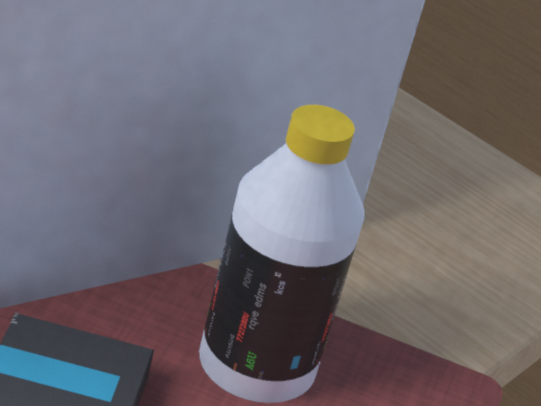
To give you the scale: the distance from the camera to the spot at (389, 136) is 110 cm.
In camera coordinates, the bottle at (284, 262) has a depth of 78.6 cm.
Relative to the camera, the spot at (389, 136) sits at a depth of 110 cm.
